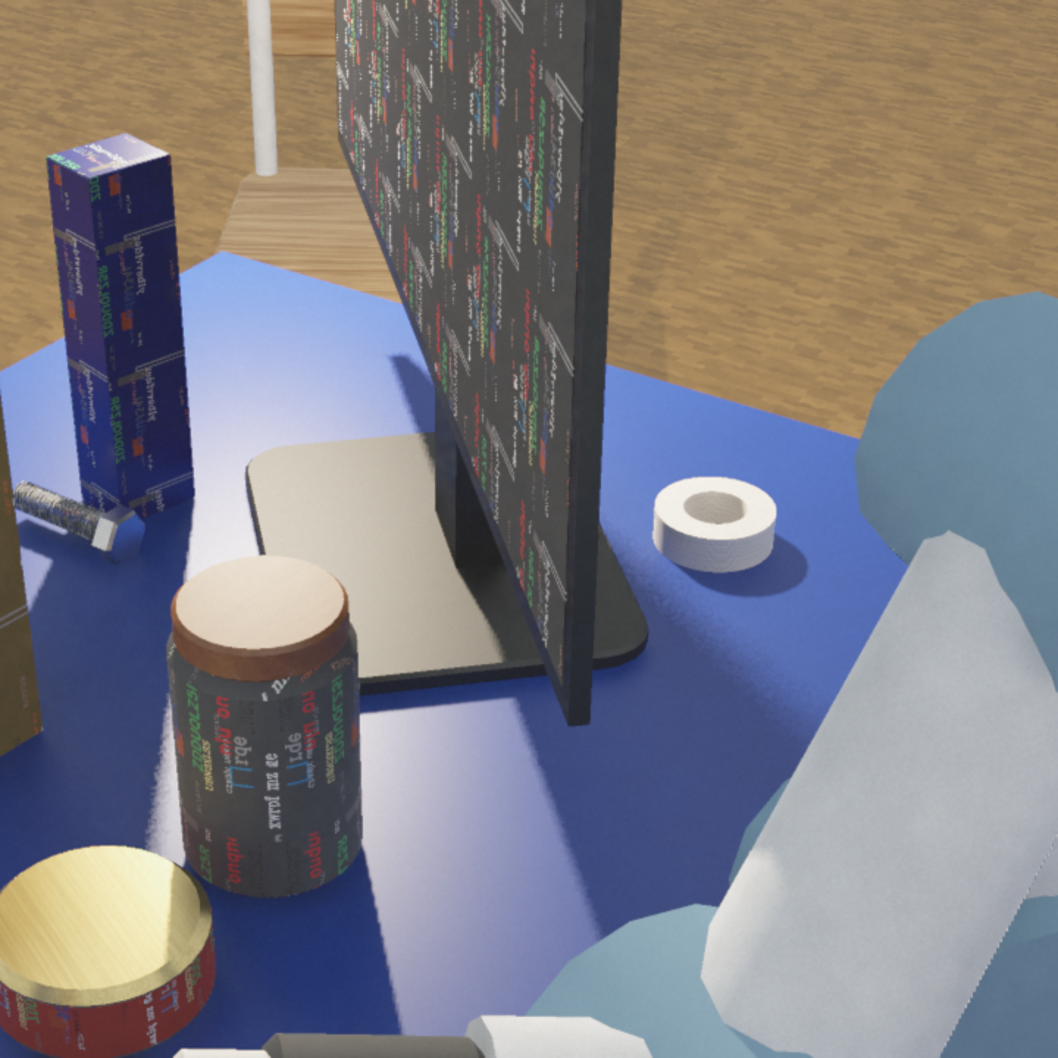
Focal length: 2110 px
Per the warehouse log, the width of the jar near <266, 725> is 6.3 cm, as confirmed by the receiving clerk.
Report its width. 6.3 cm, going by the figure you gave.
